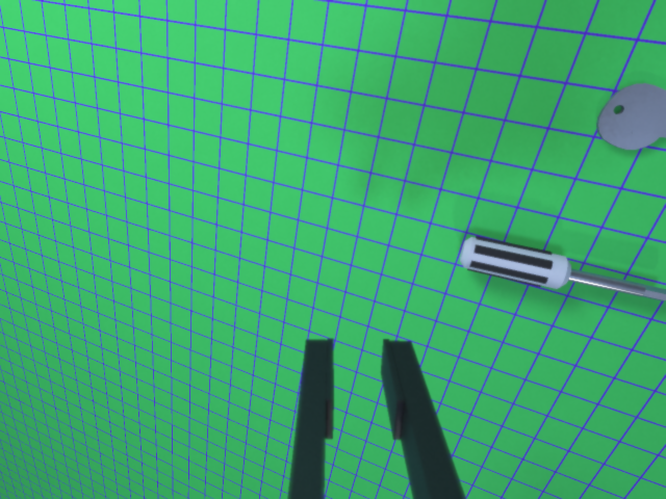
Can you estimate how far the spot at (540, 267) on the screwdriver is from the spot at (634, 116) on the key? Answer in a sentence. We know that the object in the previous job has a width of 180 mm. It comes to 78 mm.
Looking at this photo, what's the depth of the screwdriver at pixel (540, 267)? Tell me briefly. Close to 184 mm.
